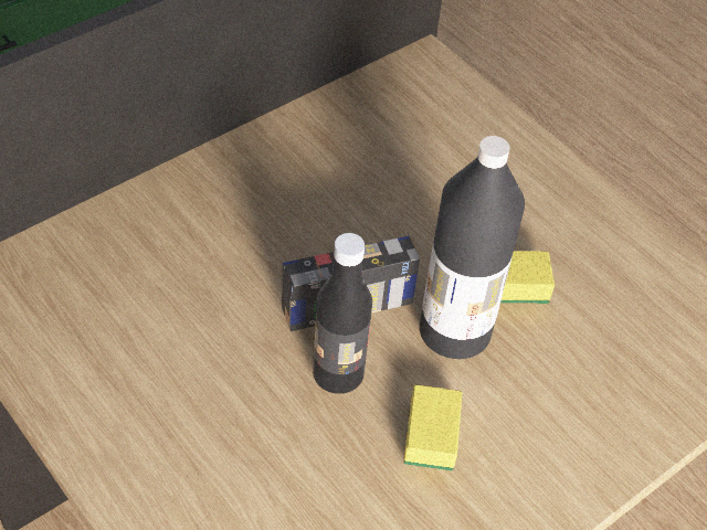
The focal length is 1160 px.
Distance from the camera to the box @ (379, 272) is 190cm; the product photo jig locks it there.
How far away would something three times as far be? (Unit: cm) It works out to 570cm.
